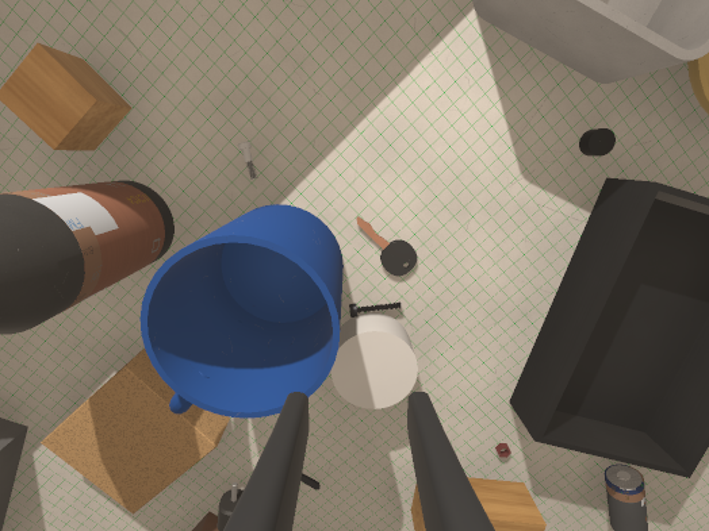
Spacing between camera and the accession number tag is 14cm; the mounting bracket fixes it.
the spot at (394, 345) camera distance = 26cm
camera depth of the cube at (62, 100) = 22cm
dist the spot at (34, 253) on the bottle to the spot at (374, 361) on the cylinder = 19cm
